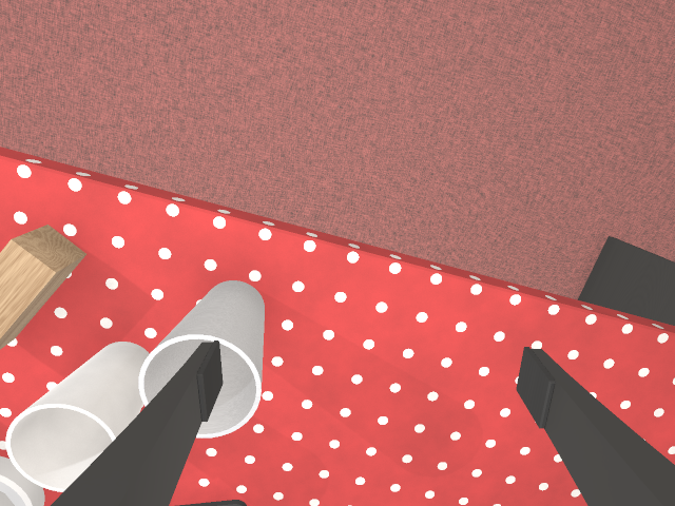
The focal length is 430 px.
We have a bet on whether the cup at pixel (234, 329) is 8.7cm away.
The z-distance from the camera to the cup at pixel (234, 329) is 26.8cm.
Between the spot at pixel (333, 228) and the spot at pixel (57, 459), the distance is 88.1cm.
